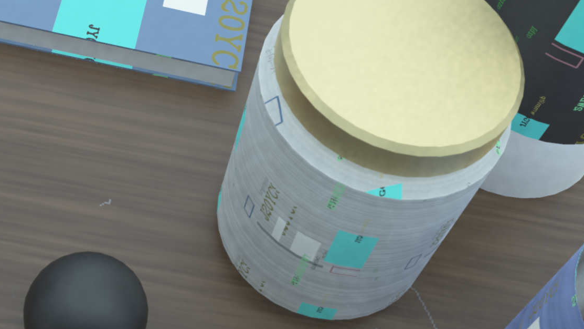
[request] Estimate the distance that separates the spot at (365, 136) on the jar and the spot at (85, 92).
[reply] 16 cm
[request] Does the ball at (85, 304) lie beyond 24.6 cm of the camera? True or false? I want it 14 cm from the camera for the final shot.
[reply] True
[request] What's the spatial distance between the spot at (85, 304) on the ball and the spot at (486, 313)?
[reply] 15.6 cm
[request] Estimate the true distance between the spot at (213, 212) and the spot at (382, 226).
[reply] 9.5 cm
